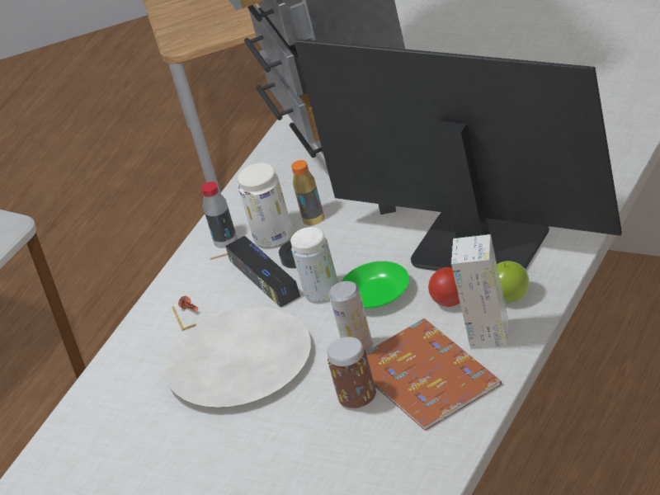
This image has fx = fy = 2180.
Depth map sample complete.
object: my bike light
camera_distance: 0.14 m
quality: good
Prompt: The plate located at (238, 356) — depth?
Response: 3.8 m

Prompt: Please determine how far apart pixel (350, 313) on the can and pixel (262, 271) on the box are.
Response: 0.3 m

